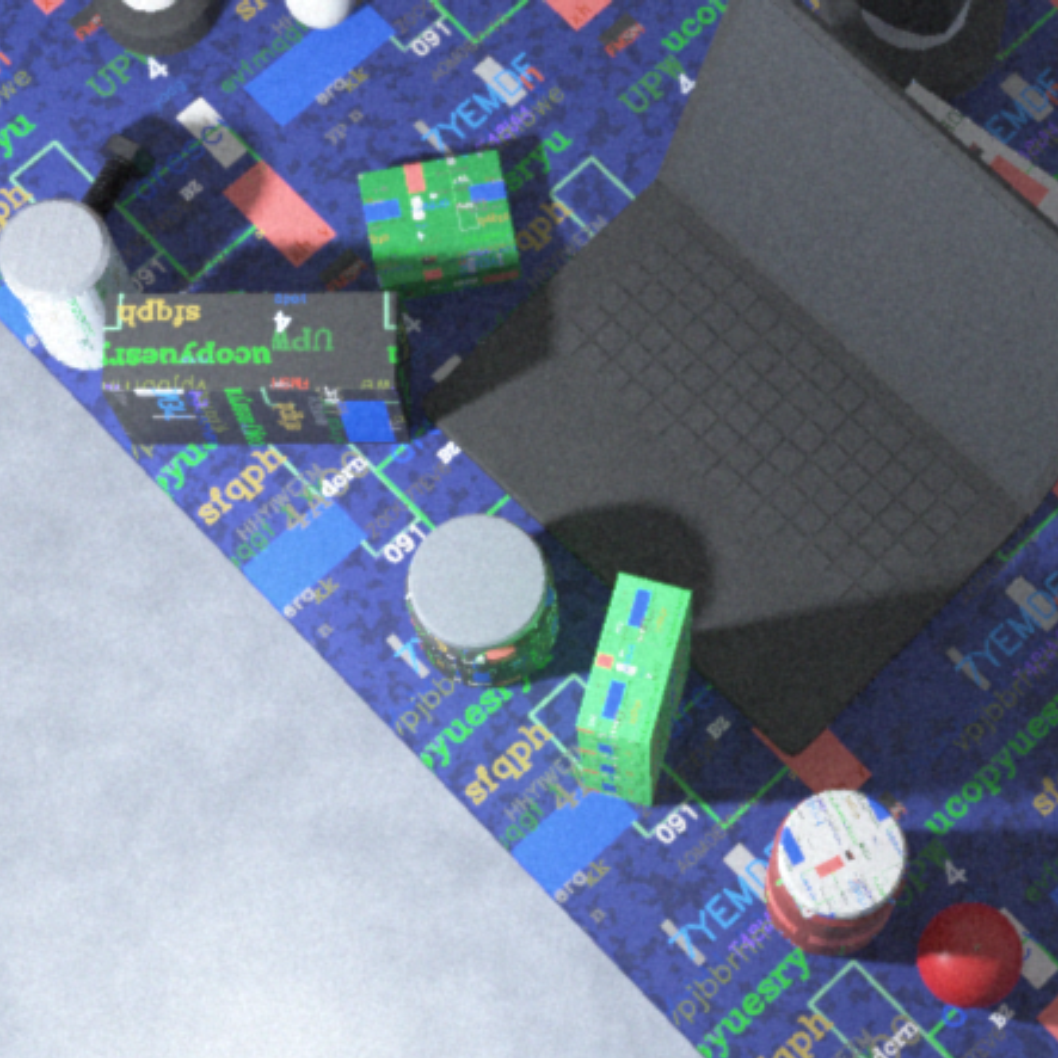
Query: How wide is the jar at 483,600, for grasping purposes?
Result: 0.3ft
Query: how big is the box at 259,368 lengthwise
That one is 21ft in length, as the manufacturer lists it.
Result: That 21ft doesn't fit this picture. I'd estimate 0.6ft.
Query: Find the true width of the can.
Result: 0.2ft
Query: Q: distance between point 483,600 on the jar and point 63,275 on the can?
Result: 1ft
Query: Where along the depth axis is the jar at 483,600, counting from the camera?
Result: 5.2ft
